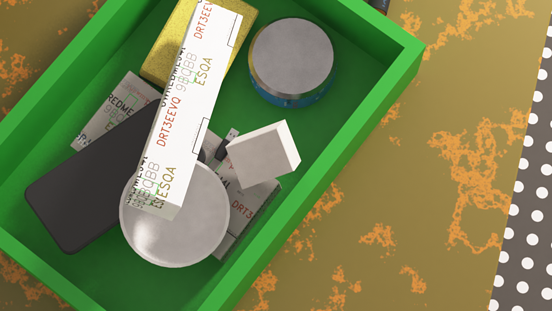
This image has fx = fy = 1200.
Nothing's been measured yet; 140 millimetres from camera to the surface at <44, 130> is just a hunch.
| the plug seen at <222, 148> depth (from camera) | 1082 millimetres |
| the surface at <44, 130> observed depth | 1138 millimetres |
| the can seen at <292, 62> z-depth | 1130 millimetres |
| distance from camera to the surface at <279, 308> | 1102 millimetres |
